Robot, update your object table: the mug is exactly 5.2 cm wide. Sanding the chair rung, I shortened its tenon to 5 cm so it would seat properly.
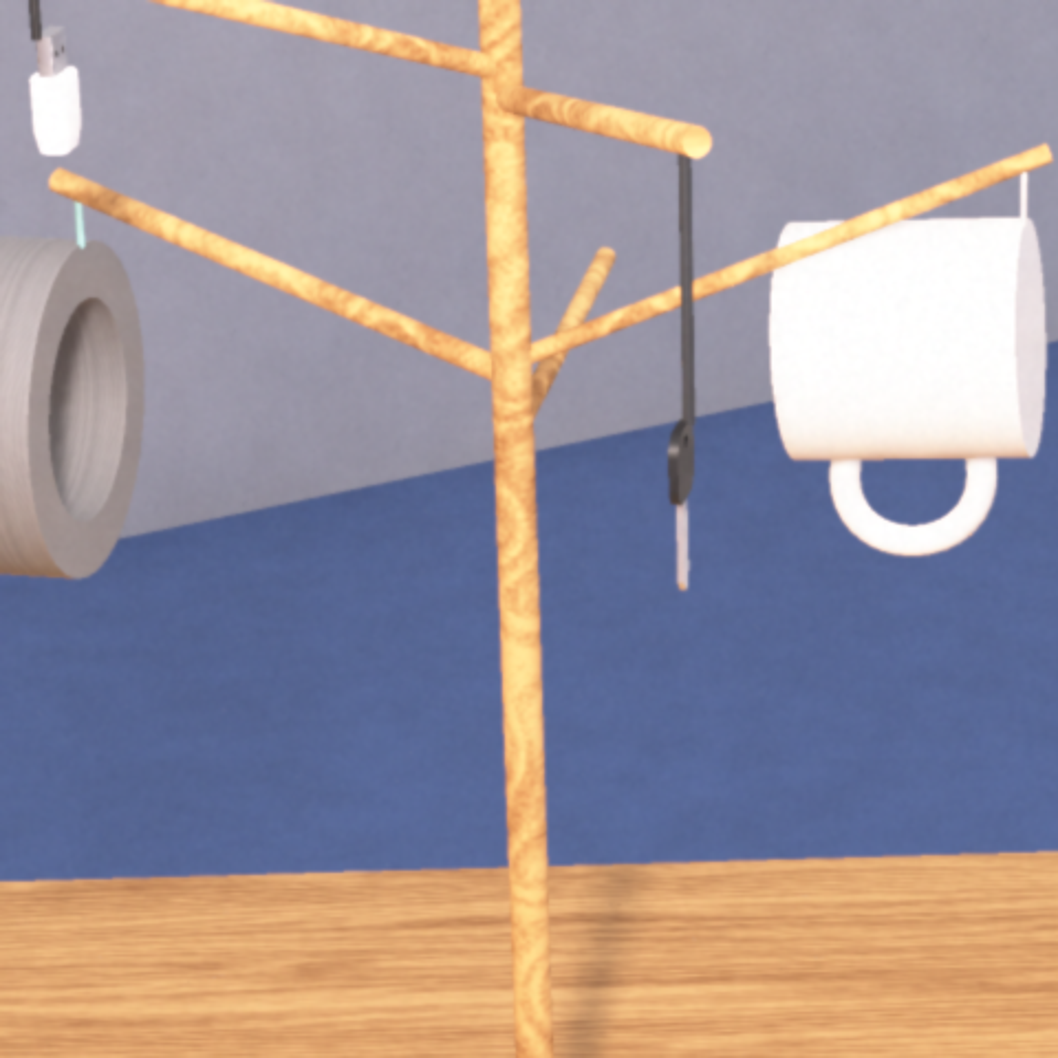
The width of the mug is 5.2 cm.
